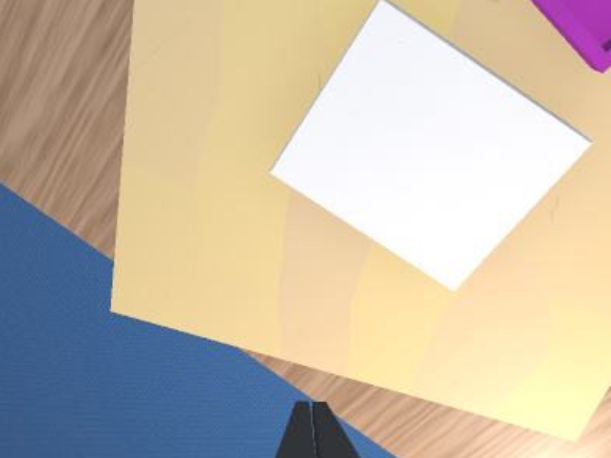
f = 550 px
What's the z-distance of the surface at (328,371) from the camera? Around 36.1 cm.
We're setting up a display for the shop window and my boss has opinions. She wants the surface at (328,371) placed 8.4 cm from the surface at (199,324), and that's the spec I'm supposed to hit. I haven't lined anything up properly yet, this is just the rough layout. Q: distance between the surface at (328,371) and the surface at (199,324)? Around 9 cm.
